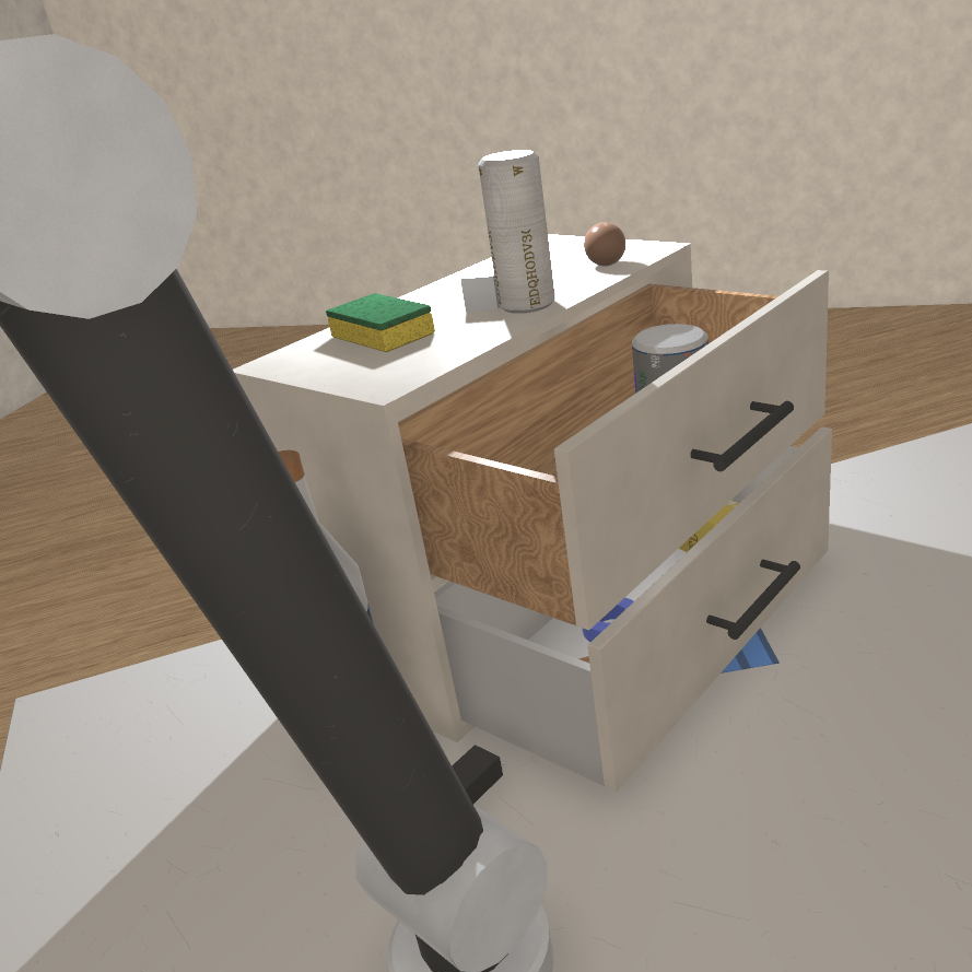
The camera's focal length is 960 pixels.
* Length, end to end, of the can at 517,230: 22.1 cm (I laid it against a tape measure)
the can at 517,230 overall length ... 22.1 cm.
